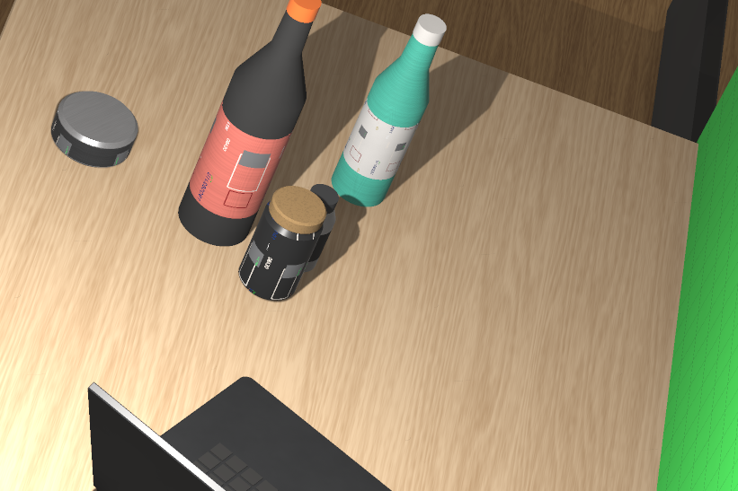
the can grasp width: 0.08 metres
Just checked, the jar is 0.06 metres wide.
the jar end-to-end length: 0.12 metres
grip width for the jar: 0.06 metres
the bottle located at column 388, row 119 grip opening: 0.06 metres
